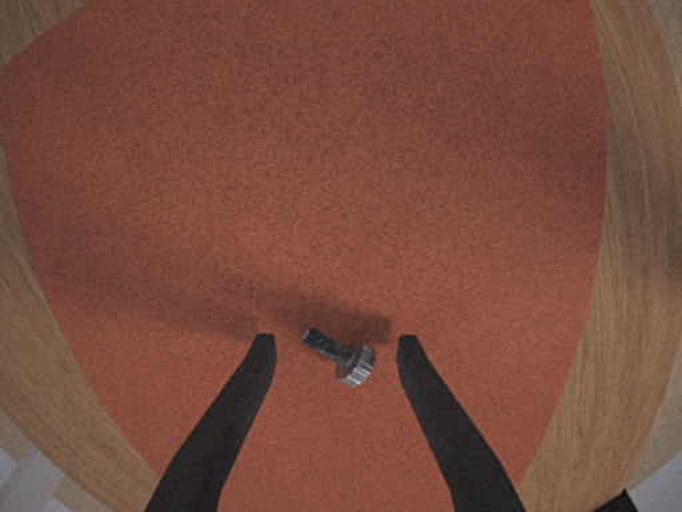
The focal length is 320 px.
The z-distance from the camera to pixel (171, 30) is 109 mm.
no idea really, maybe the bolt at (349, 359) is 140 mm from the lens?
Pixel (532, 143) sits 130 mm from the camera.
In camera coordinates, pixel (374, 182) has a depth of 138 mm.
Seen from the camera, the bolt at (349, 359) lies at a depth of 153 mm.
